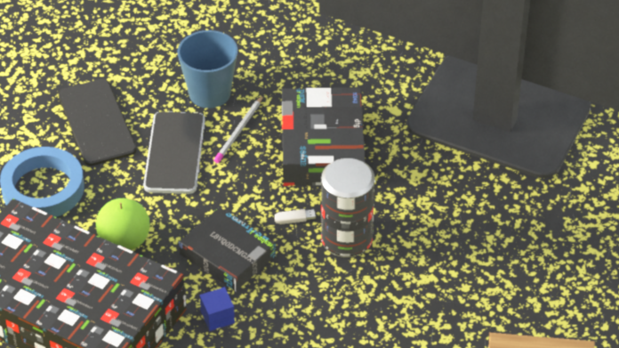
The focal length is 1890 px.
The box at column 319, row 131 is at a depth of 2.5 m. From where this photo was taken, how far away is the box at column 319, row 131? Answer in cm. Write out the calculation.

Distance from the camera ≈ 250.0 cm (given)
Answer: 250.0 cm
